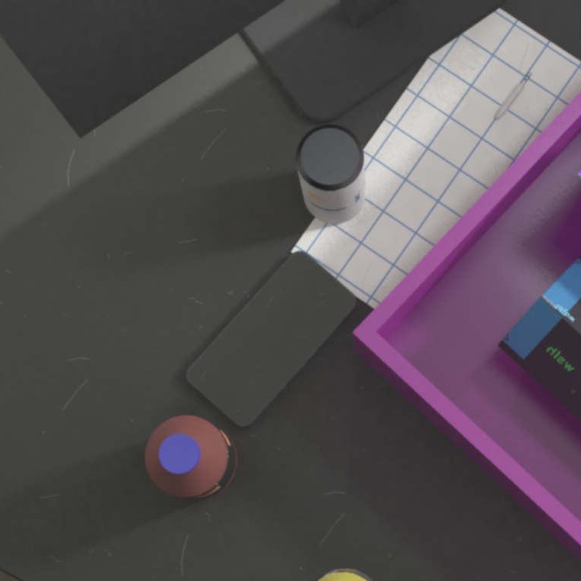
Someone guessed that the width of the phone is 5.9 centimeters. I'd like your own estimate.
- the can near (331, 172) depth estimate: 113.4 centimeters.
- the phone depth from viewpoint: 124.2 centimeters.
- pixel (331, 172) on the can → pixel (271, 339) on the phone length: 17.8 centimeters.
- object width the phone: 7.1 centimeters.
